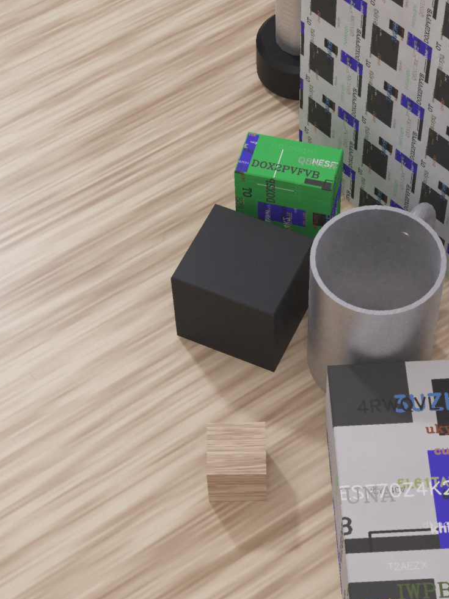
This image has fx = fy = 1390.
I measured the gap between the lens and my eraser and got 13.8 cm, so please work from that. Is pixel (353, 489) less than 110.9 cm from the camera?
Yes.
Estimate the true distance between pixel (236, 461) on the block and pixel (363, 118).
23.7 cm.
